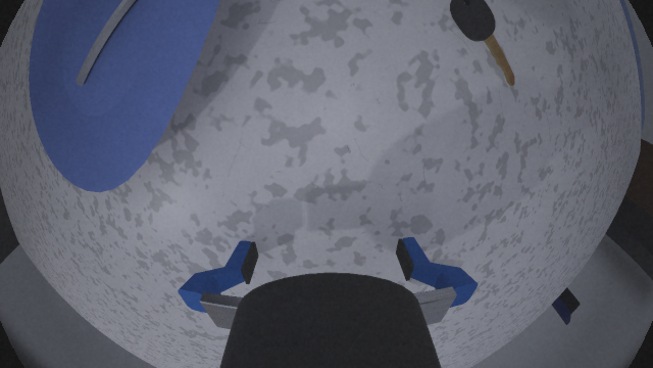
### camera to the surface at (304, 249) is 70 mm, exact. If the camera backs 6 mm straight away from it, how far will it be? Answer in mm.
76

